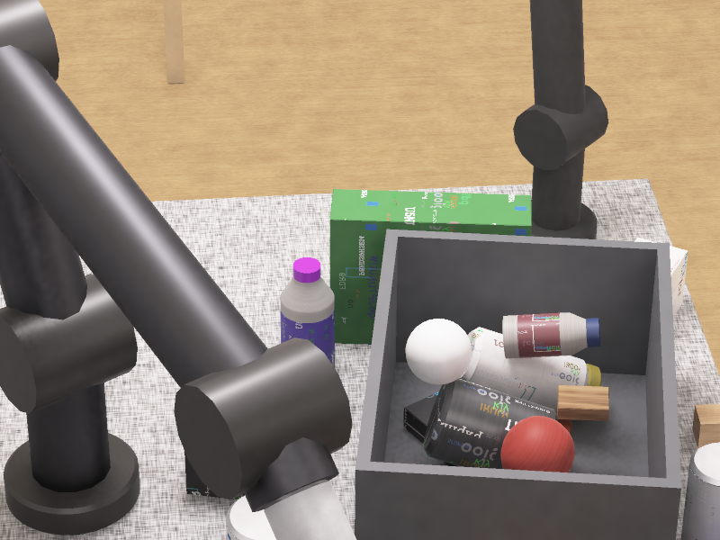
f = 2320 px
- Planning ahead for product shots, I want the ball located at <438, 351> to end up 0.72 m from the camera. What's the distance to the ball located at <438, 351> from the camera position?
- 2.3 m
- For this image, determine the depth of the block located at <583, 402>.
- 2.34 m
